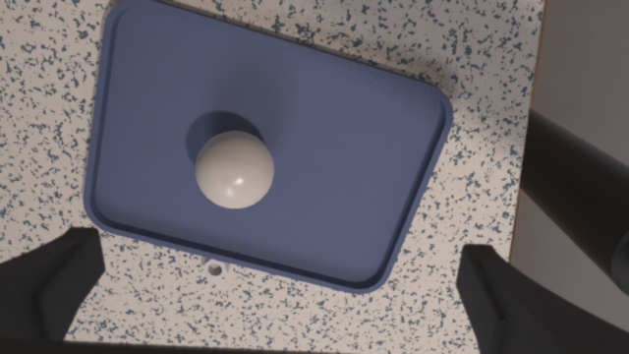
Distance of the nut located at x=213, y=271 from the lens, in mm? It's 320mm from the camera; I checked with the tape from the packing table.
320
